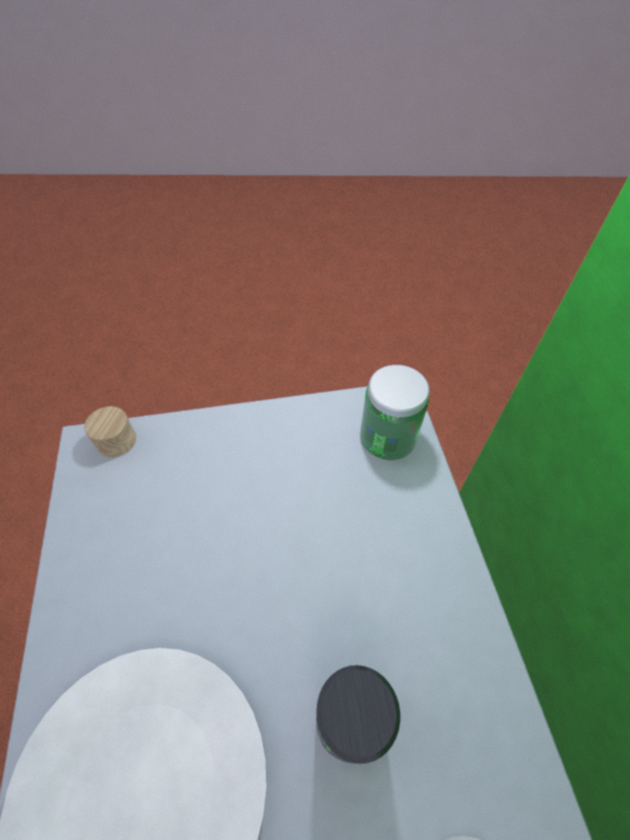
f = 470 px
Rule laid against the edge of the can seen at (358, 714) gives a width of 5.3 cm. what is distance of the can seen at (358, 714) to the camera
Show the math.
True size = 5.3 cm (given)
Edges: (316, 714), (399, 714)
Apparent size = 399 - 316 = 83 px
Distance from the camera = focal length × true size / apparent size = 470 × 5.3 / 83 = 30.0 cm
